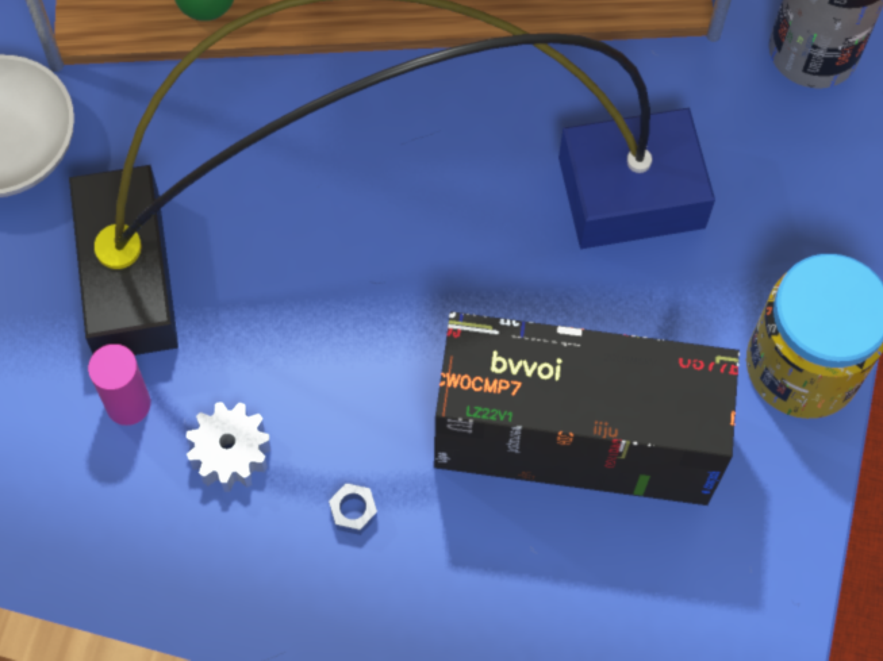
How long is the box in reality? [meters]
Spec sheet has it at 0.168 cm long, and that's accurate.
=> That 0.168 cm doesn't fit this picture. I'd estimate 0.168 m.
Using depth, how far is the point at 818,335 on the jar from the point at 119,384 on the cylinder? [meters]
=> 0.411 m
